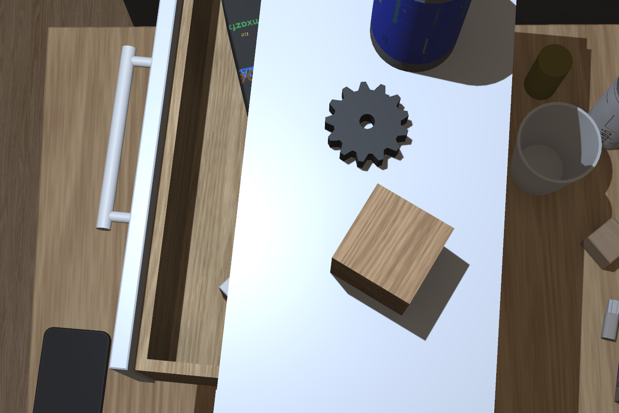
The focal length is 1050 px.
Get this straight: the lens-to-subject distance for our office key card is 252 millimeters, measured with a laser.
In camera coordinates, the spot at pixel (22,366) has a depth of 1940 millimeters.
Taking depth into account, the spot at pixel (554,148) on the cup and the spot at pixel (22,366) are 1173 millimeters apart.
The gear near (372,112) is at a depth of 684 millimeters.
